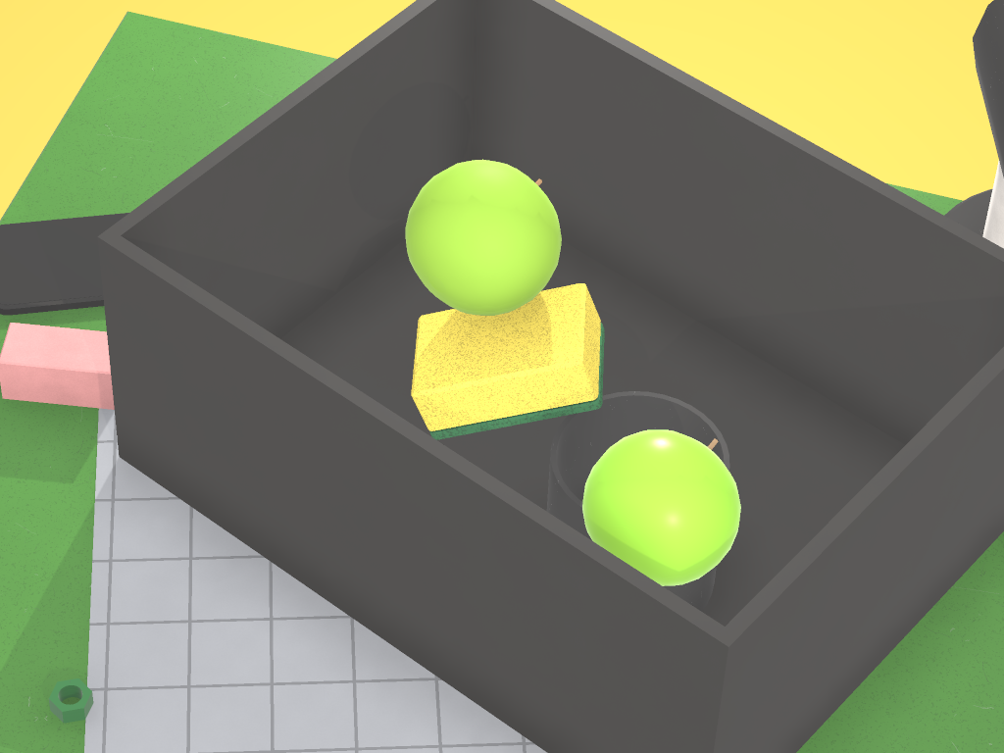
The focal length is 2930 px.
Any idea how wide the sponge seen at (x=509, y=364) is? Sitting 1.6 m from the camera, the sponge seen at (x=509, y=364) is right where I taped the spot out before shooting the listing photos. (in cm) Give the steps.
Distance ≈ 160.0 cm (from the question)
Edges: (498, 315), (520, 424)
Size in pixels = √((520 - 498)² + (424 - 315)²) = 111 px
True size = distance × size in pixels / focal length = 160.0 × 111 / 2930 = 6.1 cm
